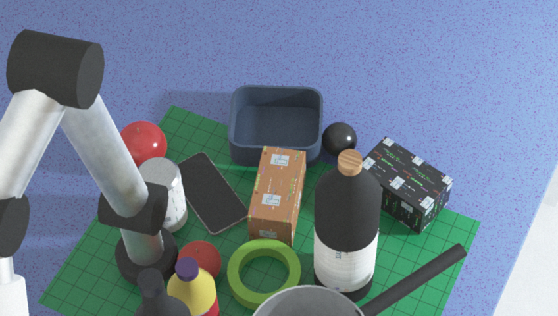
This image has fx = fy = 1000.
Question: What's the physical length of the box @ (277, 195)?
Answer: It's 0.14 m long.

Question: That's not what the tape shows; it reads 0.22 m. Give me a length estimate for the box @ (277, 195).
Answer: Using the given value, 0.22 m.

